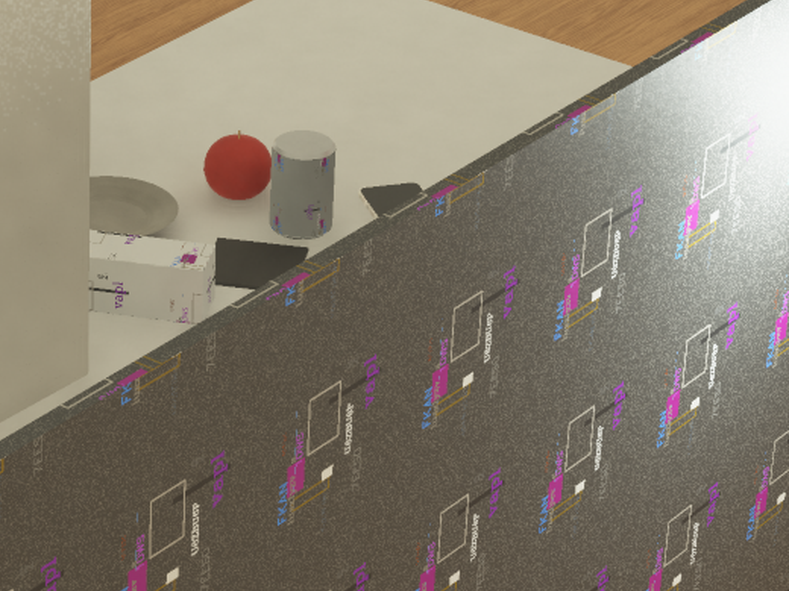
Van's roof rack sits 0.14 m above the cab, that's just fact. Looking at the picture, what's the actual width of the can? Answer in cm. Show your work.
Depth ≈ 413.9 cm
Edge pixels: (270, 183), (332, 185)
Apparent size = √((332 − 270)² + (185 − 183)²) = 62 px
Focal length ≈ 3570 px
Actual size = depth × apparent size / focal length = 413.9 × 62 / 3570 = 7.2 cm
